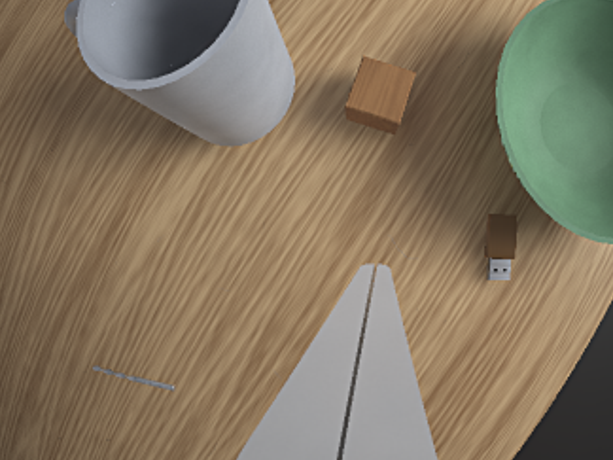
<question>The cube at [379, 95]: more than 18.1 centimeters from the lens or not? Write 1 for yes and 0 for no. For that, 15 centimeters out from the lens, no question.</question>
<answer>0.</answer>
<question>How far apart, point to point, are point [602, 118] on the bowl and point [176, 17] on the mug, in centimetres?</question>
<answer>18.9 centimeters.</answer>
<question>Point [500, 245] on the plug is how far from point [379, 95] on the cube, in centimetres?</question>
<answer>7.7 centimeters.</answer>
